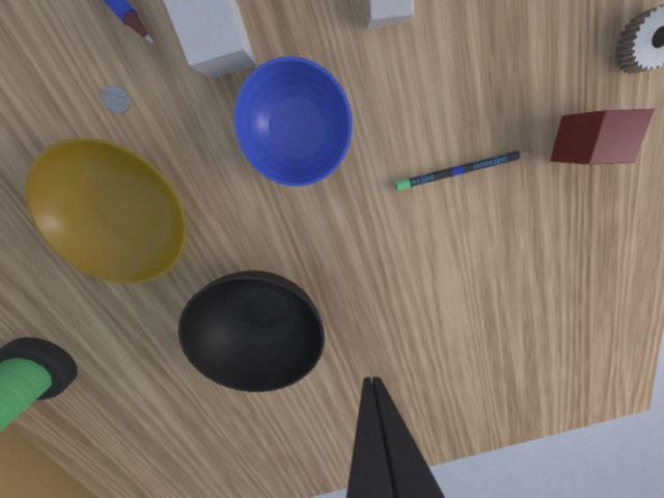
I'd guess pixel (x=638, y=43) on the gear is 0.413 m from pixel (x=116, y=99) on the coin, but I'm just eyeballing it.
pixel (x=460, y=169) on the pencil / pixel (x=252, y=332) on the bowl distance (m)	0.312
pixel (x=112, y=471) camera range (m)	0.44
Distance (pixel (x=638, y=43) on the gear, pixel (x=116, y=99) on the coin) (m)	0.474
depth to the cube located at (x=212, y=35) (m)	0.196
